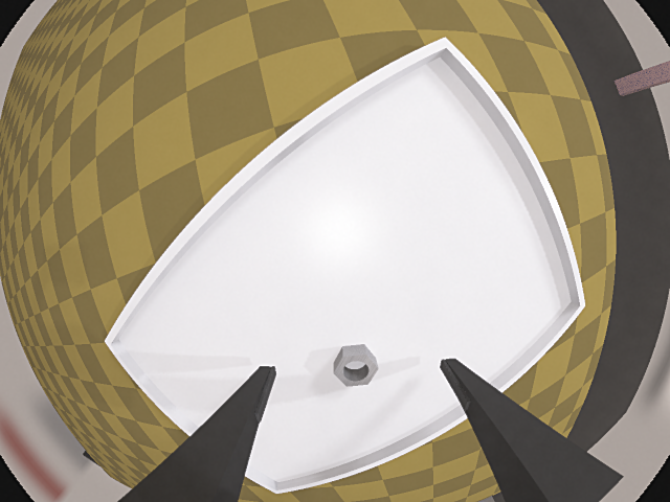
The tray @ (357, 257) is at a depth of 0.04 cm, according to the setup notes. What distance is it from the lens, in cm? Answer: Roughly 11 cm. The 0.04 cm figure must have the wrong number or unit.
